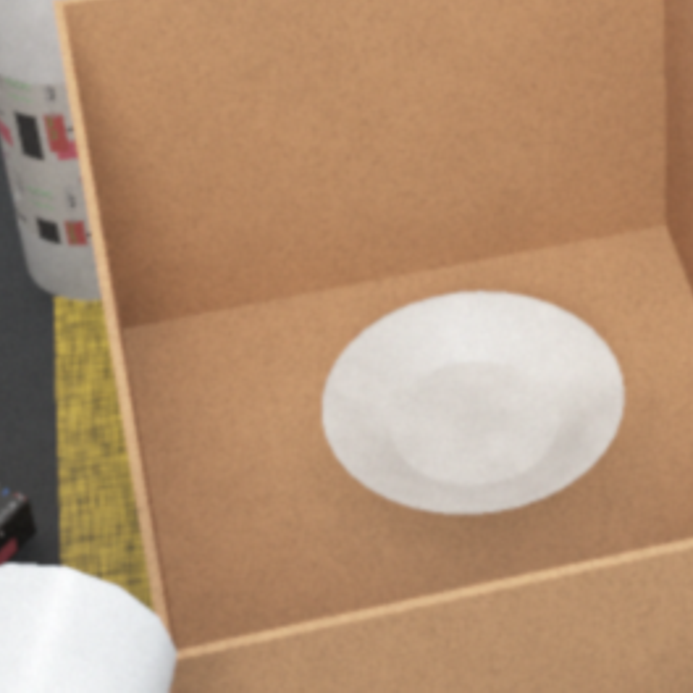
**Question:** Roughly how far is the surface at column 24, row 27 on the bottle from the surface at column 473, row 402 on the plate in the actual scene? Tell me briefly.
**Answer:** Straight line: 0.9ft.

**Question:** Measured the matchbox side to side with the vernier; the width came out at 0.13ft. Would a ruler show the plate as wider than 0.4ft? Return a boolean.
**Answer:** True

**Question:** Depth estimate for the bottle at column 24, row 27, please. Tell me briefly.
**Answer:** Roughly 4.5ft from the viewpoint.

